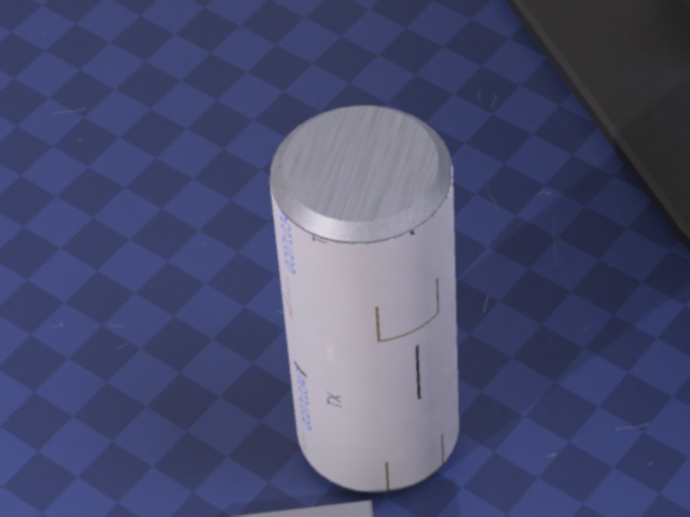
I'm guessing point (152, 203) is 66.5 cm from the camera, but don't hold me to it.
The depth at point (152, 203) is 89.7 cm.
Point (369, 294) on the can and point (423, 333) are 3.1 cm apart.
